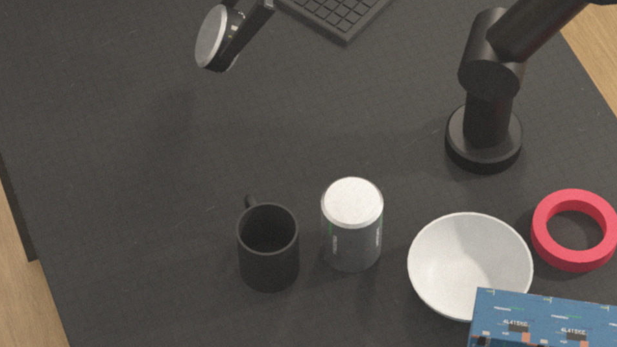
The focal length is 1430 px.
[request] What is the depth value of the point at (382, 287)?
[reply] 1.75 meters
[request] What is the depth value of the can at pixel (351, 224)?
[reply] 1.67 meters
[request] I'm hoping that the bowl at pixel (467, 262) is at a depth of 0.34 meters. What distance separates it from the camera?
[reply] 1.76 meters
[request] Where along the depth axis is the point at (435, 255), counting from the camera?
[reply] 1.76 meters
